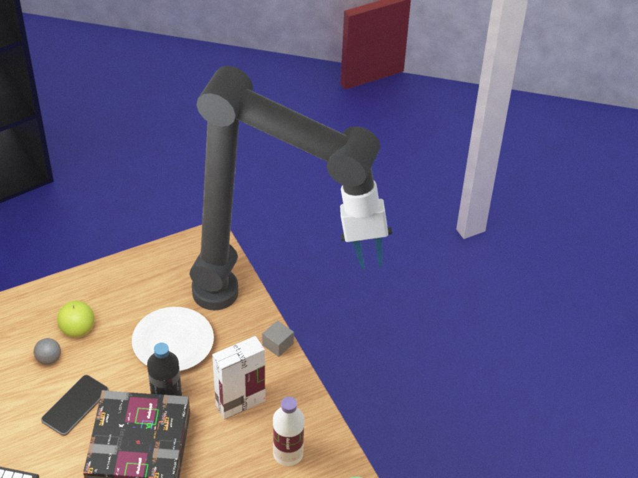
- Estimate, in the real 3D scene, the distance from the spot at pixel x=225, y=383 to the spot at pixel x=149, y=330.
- about 0.3 meters
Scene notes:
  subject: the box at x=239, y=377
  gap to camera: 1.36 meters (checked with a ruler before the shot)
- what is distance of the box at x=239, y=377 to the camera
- 1.36 meters
